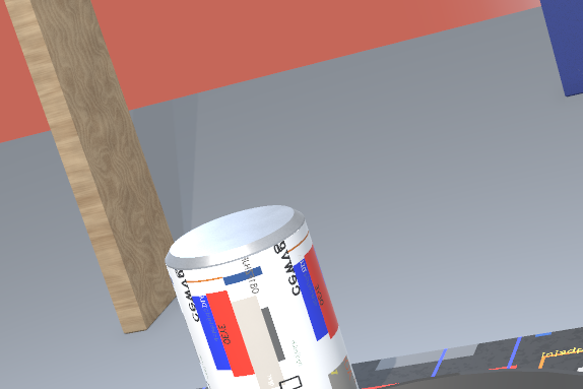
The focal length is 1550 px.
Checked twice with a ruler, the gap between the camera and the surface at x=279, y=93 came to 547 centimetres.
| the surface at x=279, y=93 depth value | 547 centimetres. |
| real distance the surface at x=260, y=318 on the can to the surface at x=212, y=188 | 364 centimetres. |
